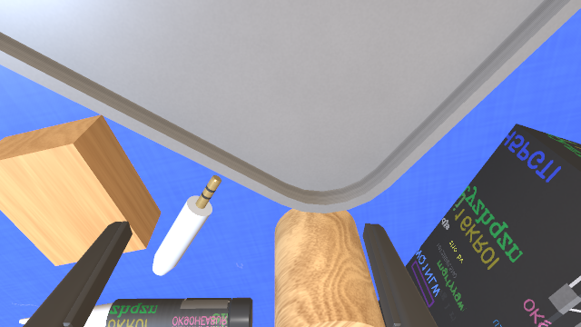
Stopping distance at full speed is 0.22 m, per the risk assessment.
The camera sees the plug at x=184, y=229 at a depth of 0.11 m.
